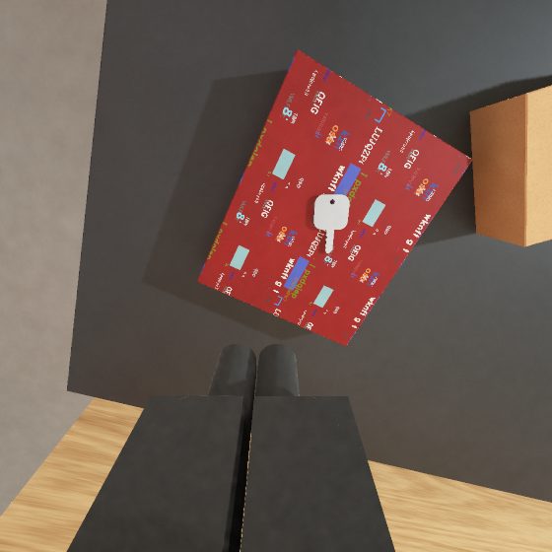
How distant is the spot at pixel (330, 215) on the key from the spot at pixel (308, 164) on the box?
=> 4.4cm
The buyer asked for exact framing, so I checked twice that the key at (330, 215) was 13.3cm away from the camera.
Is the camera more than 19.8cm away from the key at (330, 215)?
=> No
